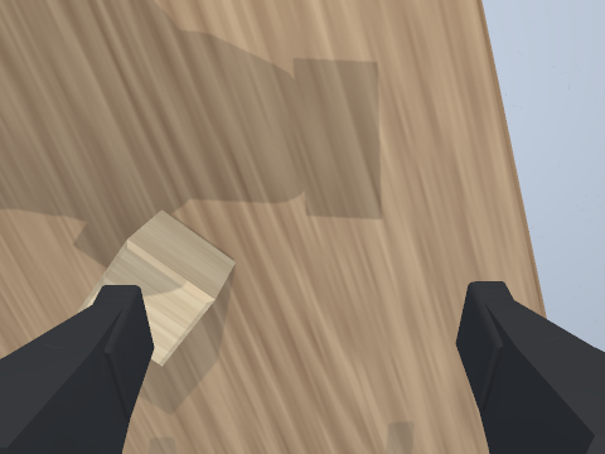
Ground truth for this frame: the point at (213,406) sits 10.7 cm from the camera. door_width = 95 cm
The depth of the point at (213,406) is 10.7 cm.
